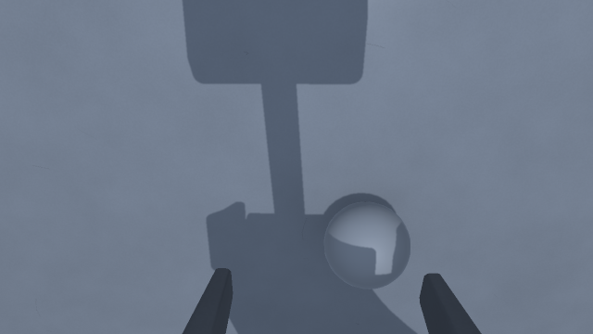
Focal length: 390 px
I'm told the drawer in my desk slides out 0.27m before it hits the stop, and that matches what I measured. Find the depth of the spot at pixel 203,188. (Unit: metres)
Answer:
0.194m
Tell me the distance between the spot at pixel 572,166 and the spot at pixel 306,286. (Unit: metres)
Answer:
0.147m
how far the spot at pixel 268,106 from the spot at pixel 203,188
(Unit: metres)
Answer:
0.054m
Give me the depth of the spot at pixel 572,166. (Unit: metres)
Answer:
0.186m
